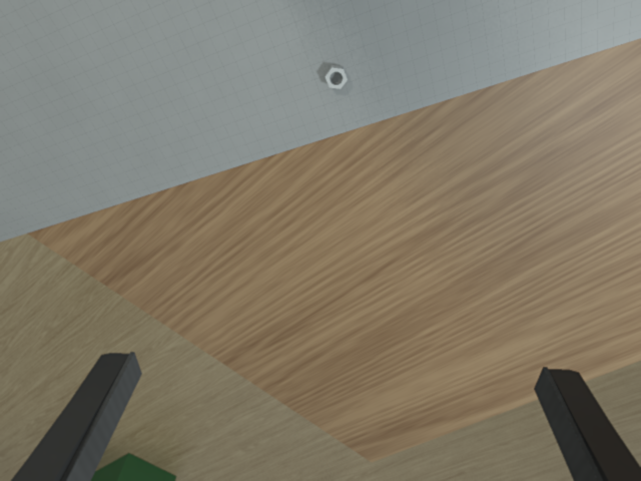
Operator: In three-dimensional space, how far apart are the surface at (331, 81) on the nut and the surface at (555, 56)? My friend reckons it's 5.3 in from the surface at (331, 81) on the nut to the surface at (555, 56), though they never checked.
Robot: 5.7 in.
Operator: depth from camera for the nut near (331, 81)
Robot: 11.3 in.
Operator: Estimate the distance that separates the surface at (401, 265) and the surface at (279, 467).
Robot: 94.6 in.
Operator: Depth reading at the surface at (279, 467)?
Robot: 95 in.
